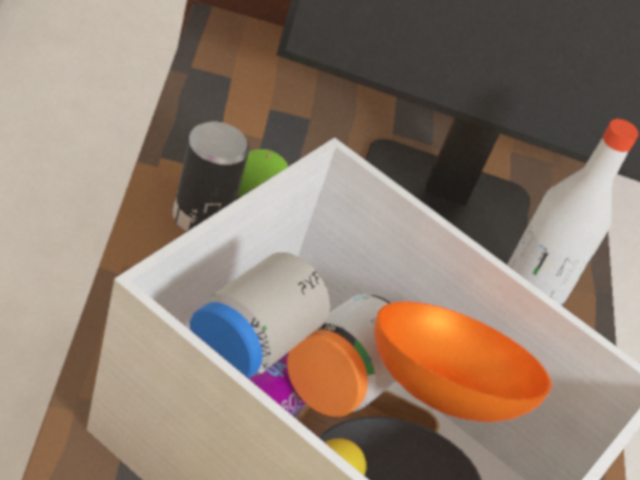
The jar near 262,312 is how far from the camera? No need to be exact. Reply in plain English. Seen from the camera, the jar near 262,312 lies at a depth of 98 cm.
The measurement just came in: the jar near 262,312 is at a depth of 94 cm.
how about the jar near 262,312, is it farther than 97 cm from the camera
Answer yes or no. No
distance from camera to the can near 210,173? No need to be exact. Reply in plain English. The camera sees the can near 210,173 at a depth of 121 cm.
